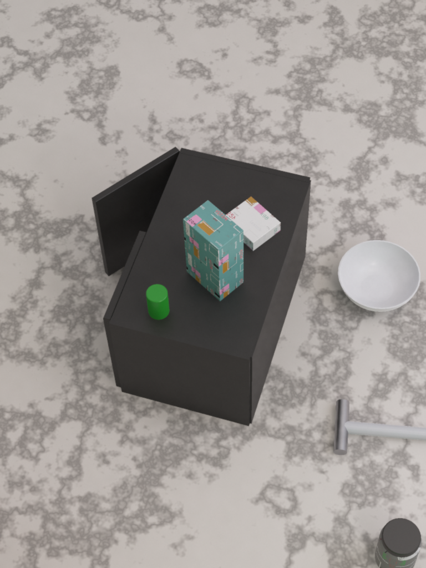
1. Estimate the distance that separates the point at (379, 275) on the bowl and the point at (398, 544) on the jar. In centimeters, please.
65
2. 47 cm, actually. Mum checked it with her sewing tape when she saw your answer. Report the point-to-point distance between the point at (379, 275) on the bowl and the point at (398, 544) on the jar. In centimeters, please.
47
